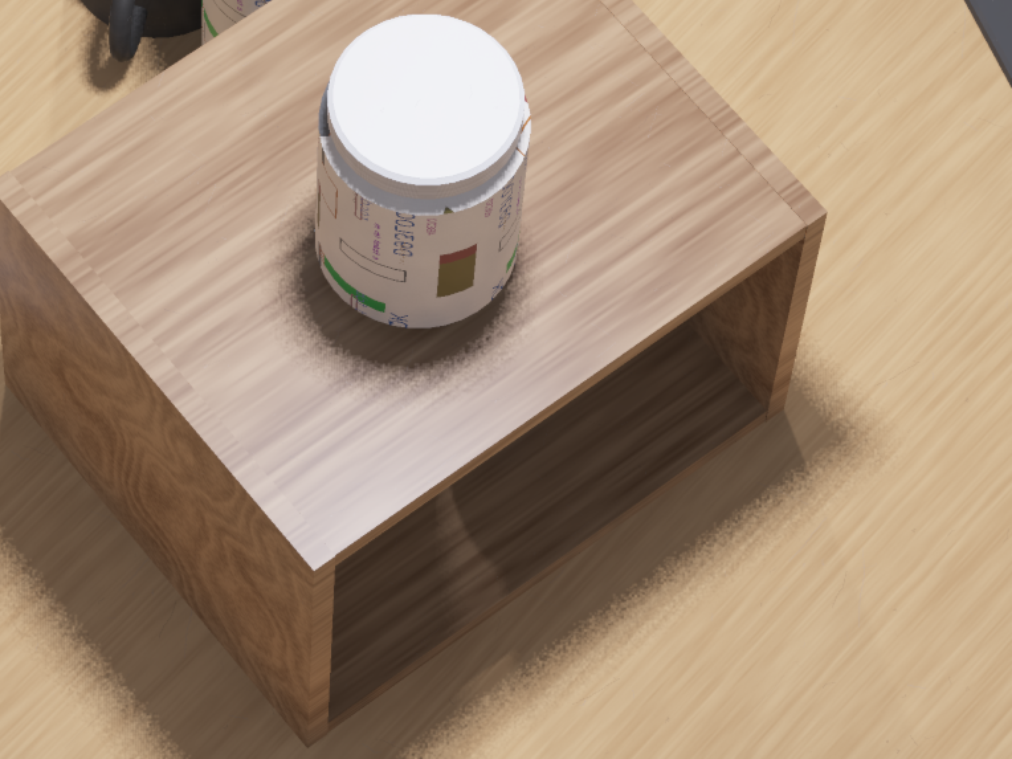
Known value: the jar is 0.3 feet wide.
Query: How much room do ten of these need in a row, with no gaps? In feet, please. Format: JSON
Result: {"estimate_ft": 3}
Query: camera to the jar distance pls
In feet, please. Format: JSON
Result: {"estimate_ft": 7.1}
